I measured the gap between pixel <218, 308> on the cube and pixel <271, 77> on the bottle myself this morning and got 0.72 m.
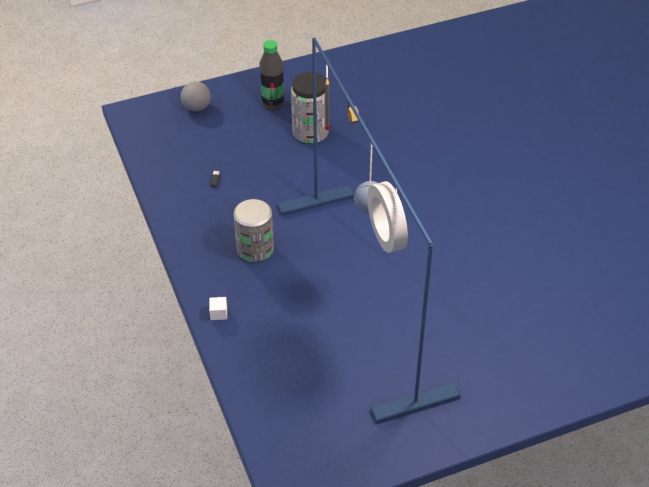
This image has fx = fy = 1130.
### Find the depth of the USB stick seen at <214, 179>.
2.81 m

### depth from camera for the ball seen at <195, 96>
2.94 m

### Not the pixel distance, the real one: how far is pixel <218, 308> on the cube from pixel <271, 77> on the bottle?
0.72 m

